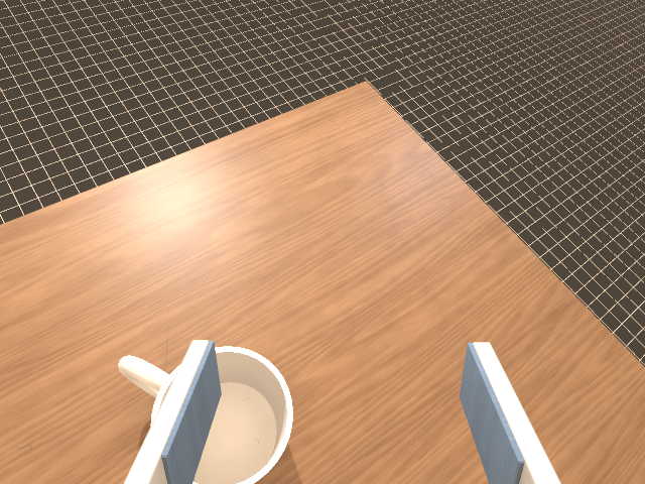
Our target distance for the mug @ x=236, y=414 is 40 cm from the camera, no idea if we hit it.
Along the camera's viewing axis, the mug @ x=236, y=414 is 29.4 cm out.
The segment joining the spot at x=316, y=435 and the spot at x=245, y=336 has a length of 8.5 cm.
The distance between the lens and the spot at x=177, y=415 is 10.8 cm.
